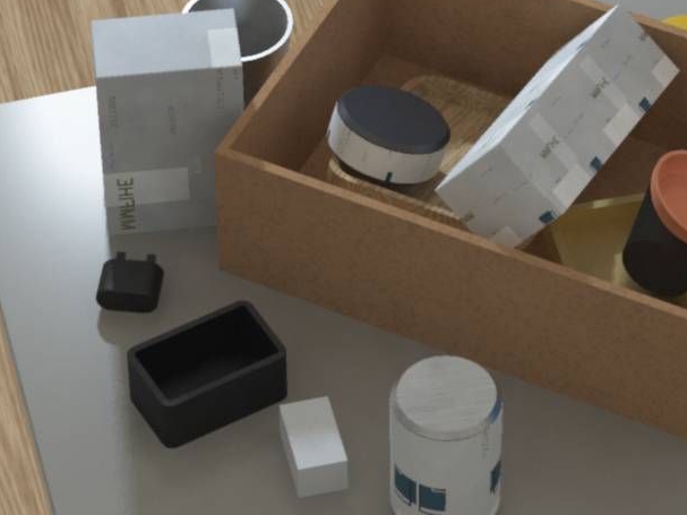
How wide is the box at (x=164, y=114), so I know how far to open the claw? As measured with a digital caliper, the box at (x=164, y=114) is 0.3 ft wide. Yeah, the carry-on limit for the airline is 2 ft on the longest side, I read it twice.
You said it's 0.3 ft.
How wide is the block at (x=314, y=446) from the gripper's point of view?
0.1 ft wide.
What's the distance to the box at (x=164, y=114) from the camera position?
7.8 ft from the camera.
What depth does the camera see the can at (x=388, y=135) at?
The depth is 7.8 ft.
